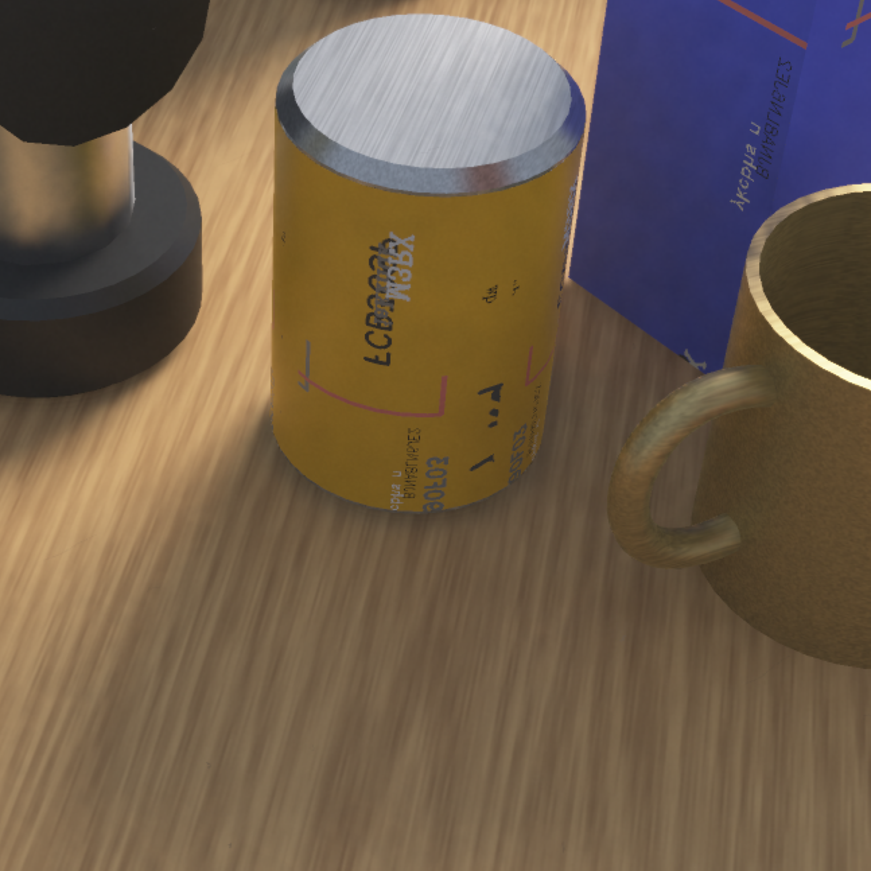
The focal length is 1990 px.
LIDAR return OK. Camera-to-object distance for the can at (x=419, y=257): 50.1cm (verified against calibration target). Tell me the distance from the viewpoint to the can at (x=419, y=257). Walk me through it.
Distance from the camera ~ 50.1 cm (as stated)
Answer: 50.1 cm
